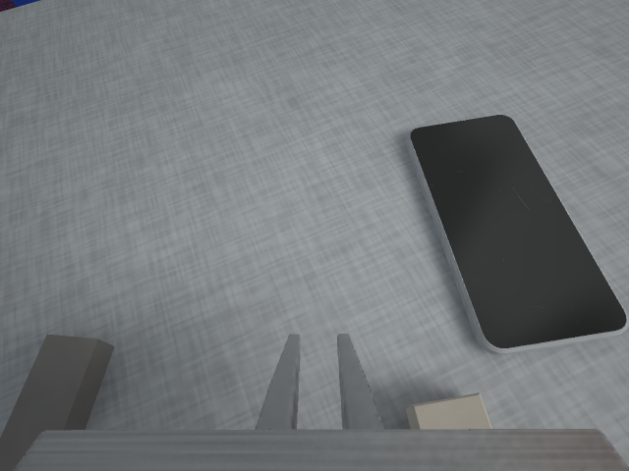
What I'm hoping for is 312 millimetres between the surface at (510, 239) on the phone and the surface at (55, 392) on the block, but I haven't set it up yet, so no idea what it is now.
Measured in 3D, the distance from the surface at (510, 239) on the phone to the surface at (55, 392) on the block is 253 millimetres.
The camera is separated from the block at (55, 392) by 187 millimetres.
